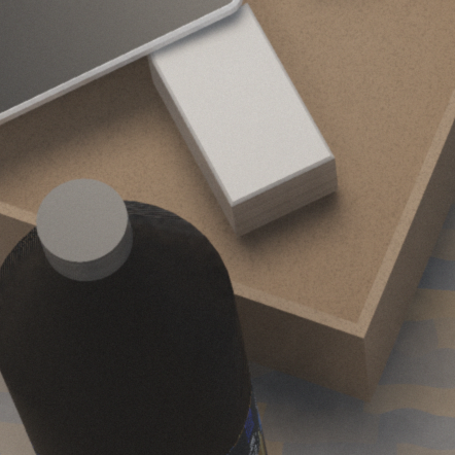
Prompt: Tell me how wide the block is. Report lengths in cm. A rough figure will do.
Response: 5 centimetres.

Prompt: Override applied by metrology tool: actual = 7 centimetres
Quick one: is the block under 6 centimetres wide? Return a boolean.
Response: False

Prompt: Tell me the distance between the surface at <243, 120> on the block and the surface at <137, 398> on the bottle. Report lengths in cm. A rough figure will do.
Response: 38 centimetres.

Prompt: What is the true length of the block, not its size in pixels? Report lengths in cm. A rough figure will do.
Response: 12 centimetres.

